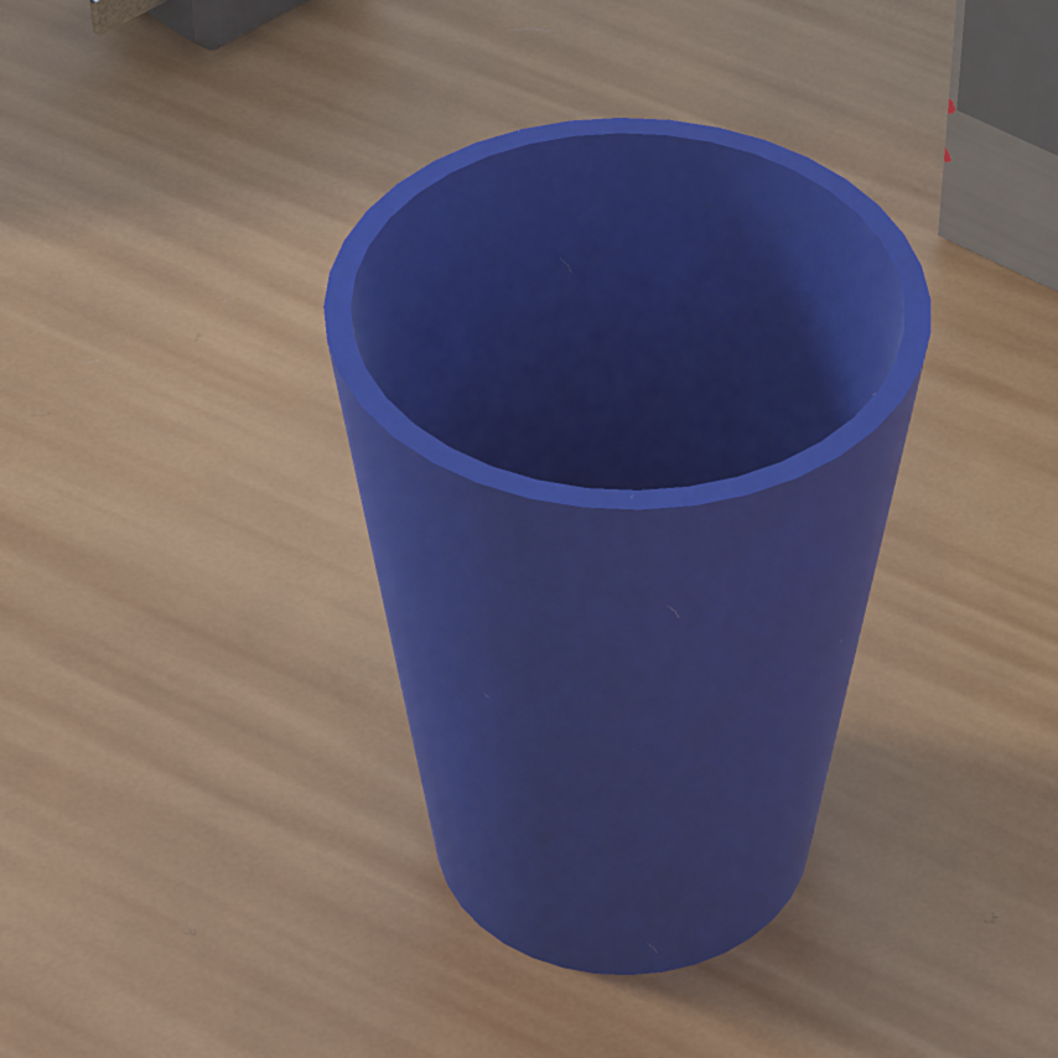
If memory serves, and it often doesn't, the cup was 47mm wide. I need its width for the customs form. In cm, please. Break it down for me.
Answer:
Depth ≈ 45.0 cm
Edge pixels: (382, 595), (893, 486)
Size in the image = √((893 − 382)² + (595 − 486)²) = 522 px
Focal length ≈ 3960 px
Physical size = depth × size in the image / focal length = 45.0 × 522 / 3960 = 5.9 cm
